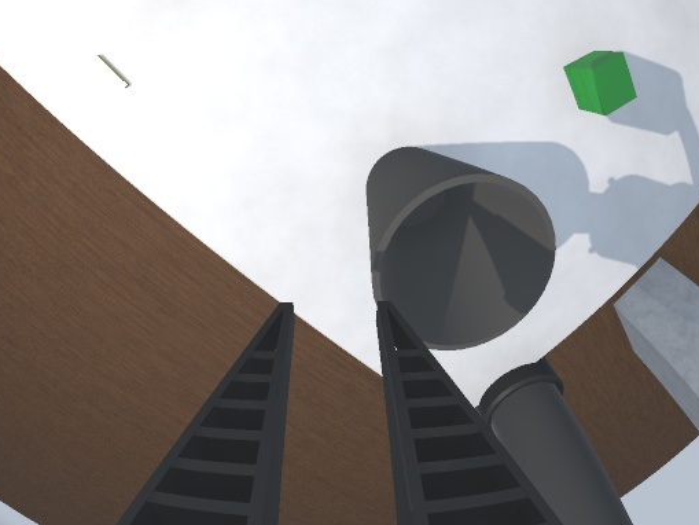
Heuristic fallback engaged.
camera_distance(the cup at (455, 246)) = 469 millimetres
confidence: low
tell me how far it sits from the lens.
Around 221 millimetres.
